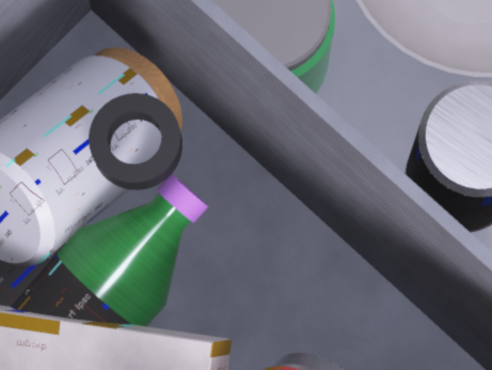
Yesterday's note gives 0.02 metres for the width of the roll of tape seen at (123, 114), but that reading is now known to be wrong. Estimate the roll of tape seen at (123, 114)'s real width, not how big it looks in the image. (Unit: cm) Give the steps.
Depth ≈ 130.1 cm
Endpoints: (94, 162), (177, 120)
Span in pixels = √((177 - 94)² + (162 - 120)²) = 93 px
Focal length ≈ 2210 px
True span = depth × span in pixels / focal length = 130.1 × 93 / 2210 = 5.5 cm
